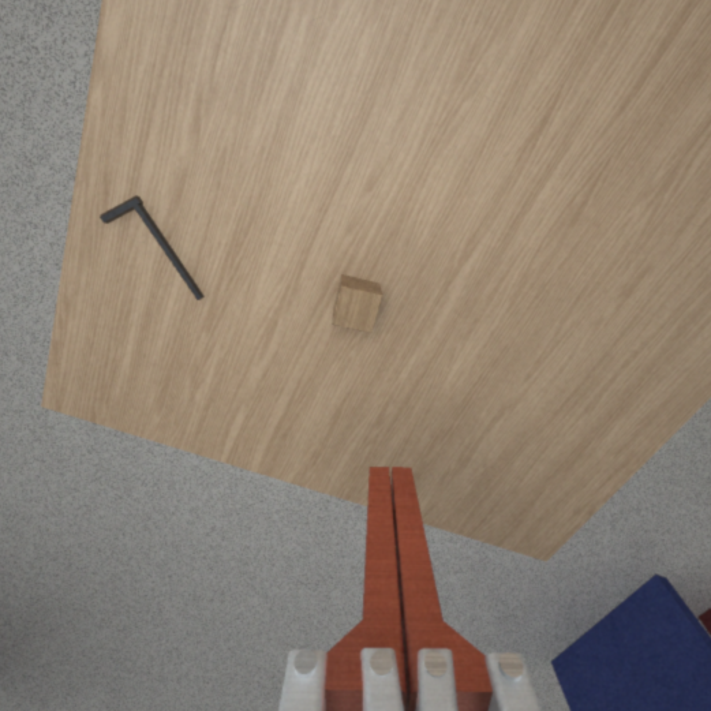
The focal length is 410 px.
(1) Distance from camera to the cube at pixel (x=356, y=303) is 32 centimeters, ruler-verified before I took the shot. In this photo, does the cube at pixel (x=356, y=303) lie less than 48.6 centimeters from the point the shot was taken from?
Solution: yes
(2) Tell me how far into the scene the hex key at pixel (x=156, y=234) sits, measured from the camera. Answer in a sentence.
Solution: The range from the camera to the hex key at pixel (x=156, y=234) is 31.8 centimeters.
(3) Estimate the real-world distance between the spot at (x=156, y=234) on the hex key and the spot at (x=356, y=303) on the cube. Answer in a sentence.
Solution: Measured point to point, the spot at (x=156, y=234) on the hex key and the spot at (x=356, y=303) on the cube are 16.2 centimeters apart.
